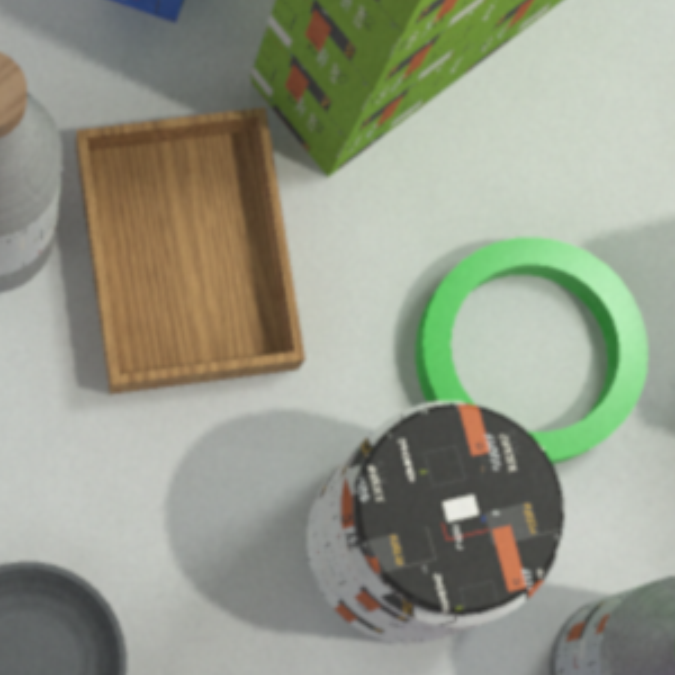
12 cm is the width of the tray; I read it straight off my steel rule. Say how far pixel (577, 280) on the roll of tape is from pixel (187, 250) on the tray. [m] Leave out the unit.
0.241
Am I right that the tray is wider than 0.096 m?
Yes.
